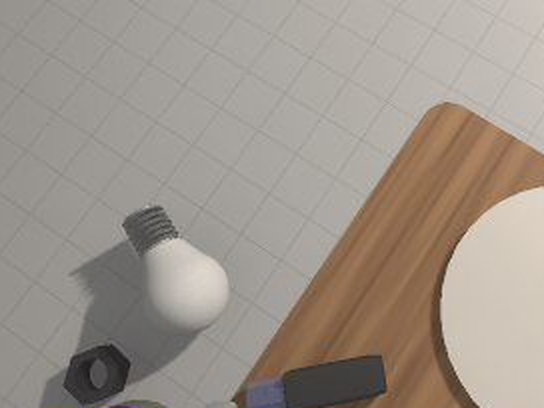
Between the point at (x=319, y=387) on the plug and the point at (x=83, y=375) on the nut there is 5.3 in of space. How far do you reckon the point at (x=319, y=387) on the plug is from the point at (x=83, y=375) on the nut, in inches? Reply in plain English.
Taking depth into account, the point at (x=319, y=387) on the plug and the point at (x=83, y=375) on the nut are 5.3 in apart.

